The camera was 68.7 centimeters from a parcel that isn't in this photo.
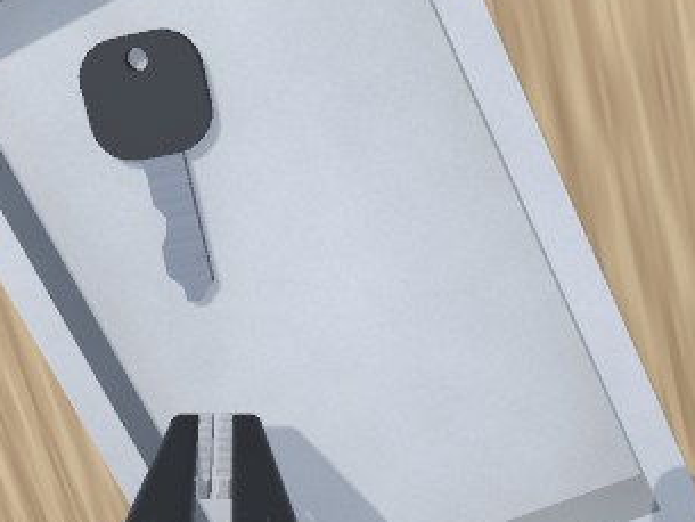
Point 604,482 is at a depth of 16.9 centimeters.
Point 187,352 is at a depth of 16.2 centimeters.
